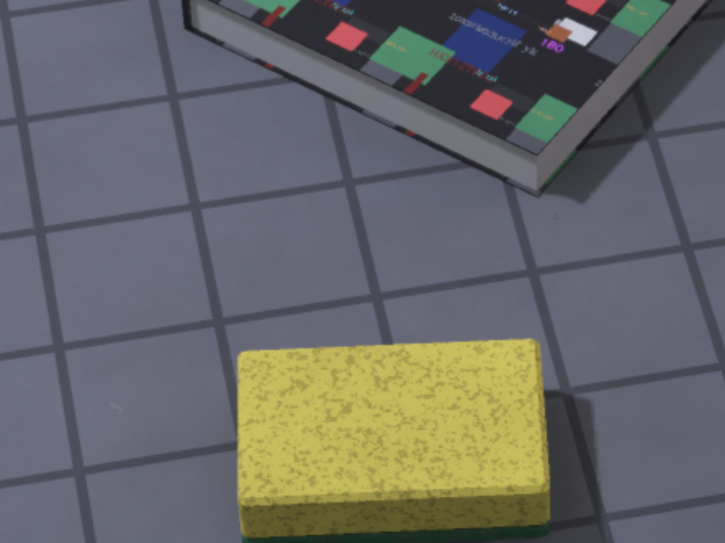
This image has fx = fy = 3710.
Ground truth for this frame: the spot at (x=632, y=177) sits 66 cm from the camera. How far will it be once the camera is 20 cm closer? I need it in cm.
46 cm
